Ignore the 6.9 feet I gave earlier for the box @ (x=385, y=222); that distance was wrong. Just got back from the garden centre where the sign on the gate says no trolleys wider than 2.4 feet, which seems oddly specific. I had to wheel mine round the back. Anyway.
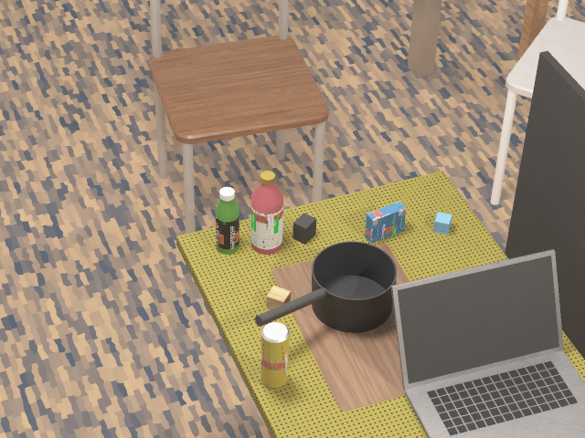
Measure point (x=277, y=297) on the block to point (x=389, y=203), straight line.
That's roughly 1.4 feet.
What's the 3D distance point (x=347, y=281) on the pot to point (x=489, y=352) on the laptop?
It's about 1.2 feet.
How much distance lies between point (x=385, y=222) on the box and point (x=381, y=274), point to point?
approx 0.5 feet
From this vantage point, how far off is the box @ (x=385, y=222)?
The depth is 9.5 feet.
